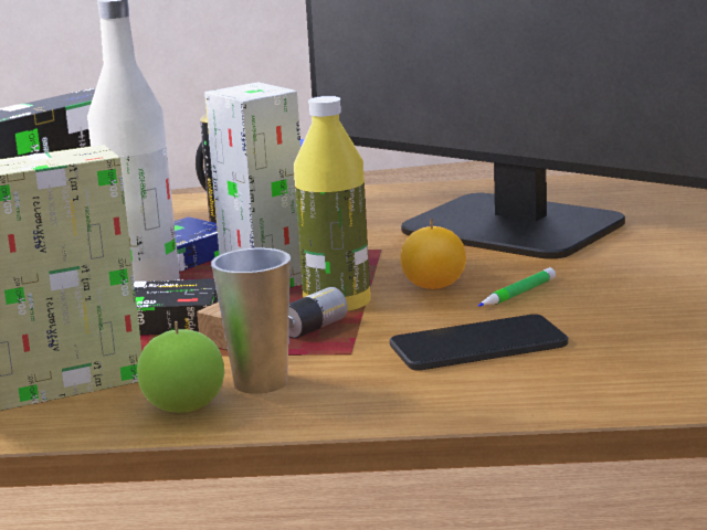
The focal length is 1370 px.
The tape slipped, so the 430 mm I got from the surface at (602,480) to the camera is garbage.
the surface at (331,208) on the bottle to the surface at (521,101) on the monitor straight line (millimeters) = 322
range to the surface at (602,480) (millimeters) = 2460
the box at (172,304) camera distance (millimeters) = 1304
